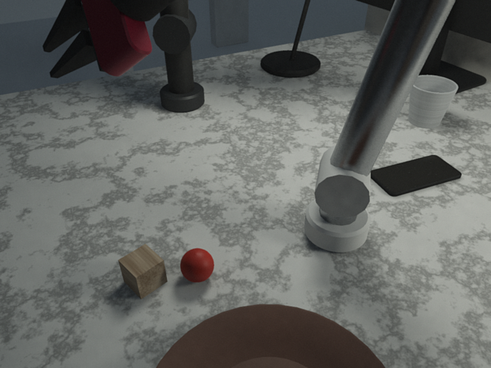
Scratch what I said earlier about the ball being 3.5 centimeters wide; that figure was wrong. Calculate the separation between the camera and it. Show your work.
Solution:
Real span ≈ 4.1 cm
Endpoints: (180, 265), (214, 265)
Span in the image = 214 − 180 = 34 px
Focal length ≈ 430 px
Distance = focal length × real span / span in the image = 430 × 4.1 / 34 = 51.9 cm
